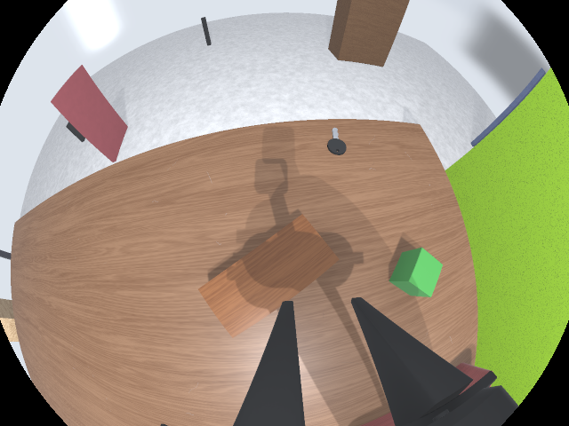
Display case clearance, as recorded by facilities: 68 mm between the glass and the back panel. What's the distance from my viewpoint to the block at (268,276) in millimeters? 152
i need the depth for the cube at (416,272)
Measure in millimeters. 145
